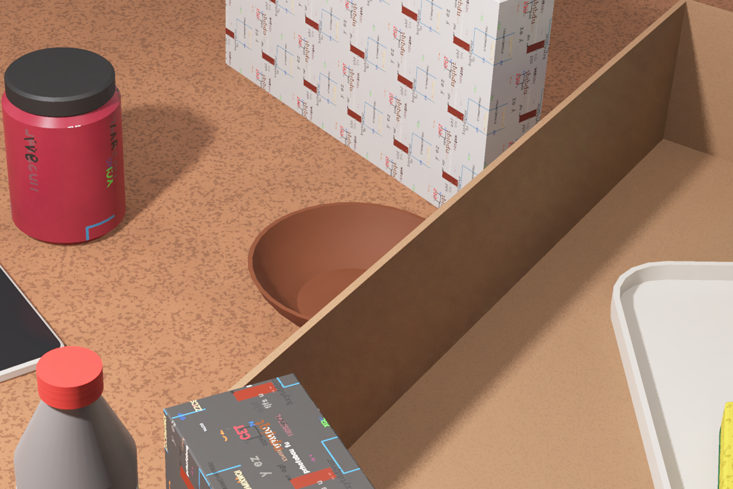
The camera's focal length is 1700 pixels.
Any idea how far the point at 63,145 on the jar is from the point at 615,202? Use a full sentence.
The 3D distance between the point at 63,145 on the jar and the point at 615,202 comes to 0.398 meters.
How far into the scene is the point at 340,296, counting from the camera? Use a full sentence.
The depth of the point at 340,296 is 0.927 meters.
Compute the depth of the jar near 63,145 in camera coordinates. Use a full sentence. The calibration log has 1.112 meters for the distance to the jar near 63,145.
The scene depth at the jar near 63,145 is 1.112 meters.
